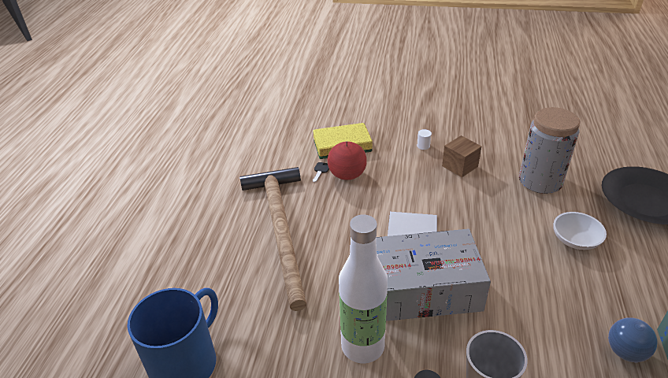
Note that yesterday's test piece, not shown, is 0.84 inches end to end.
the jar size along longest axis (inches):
5.9
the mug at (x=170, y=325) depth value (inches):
30
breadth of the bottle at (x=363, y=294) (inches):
2.3
